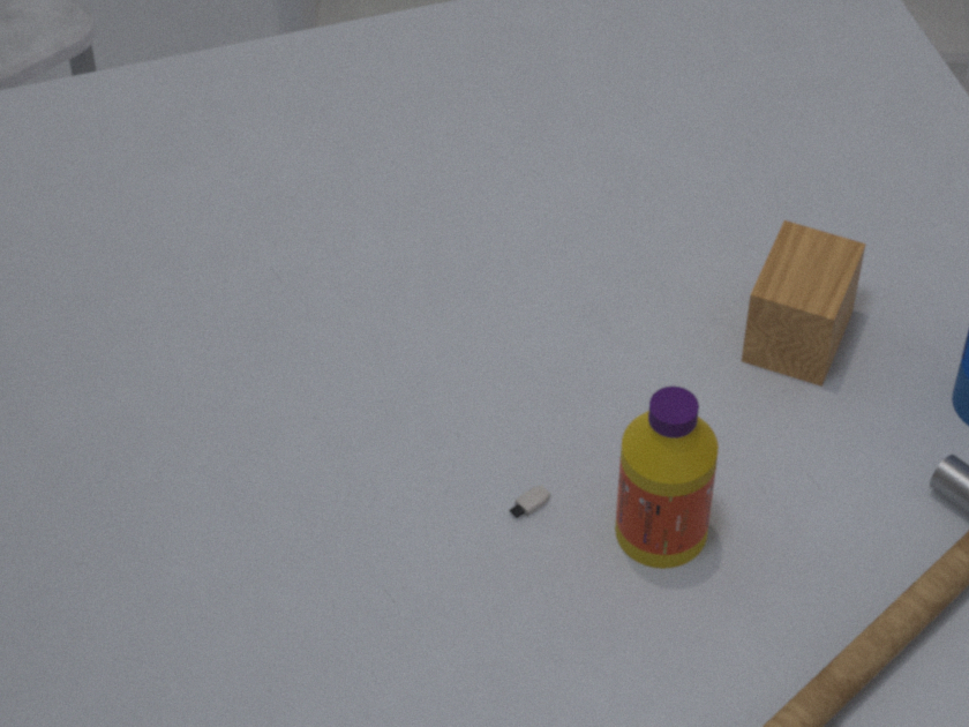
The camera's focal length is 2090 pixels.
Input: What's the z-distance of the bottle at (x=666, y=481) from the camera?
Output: I'd estimate 1.27 meters.
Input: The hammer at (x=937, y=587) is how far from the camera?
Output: 1.3 meters or so.
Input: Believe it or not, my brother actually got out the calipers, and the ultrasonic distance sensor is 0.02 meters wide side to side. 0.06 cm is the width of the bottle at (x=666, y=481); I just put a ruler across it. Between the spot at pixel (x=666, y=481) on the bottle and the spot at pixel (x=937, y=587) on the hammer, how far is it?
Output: 0.19 meters or so.
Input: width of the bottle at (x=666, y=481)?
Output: It looks closer to 0.06 meters, so I'd double-check that 0.06 cm.
